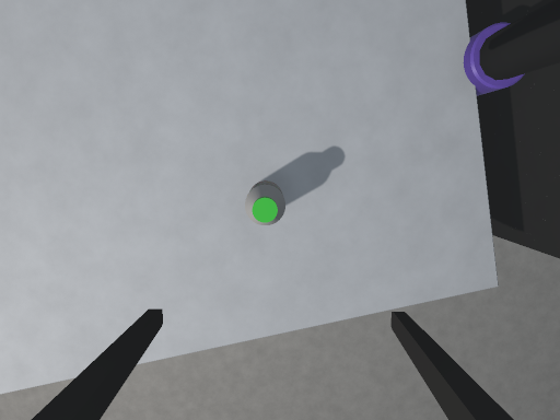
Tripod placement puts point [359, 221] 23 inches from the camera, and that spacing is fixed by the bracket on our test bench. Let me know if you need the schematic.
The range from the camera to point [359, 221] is 23 inches.
